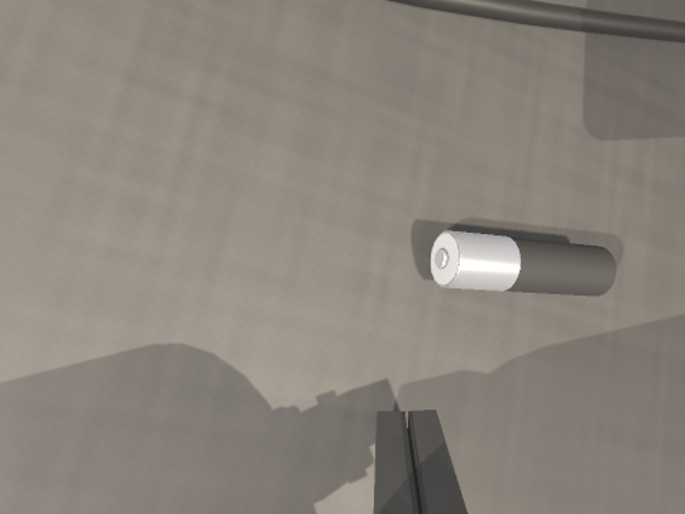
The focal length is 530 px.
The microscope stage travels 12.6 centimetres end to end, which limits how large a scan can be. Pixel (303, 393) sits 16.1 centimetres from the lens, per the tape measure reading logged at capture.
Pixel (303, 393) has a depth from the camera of 16.1 centimetres.
